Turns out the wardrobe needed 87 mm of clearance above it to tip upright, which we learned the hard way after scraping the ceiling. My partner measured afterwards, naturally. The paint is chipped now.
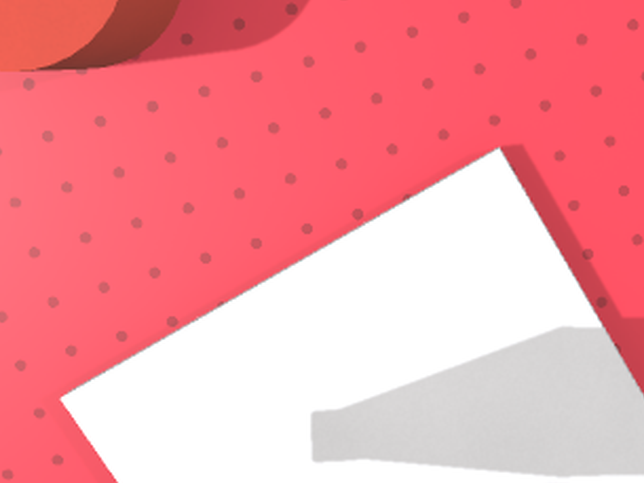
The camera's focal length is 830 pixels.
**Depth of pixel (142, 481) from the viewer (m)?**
Roughly 0.185 m.

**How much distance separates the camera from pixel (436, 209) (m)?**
Roughly 0.16 m.

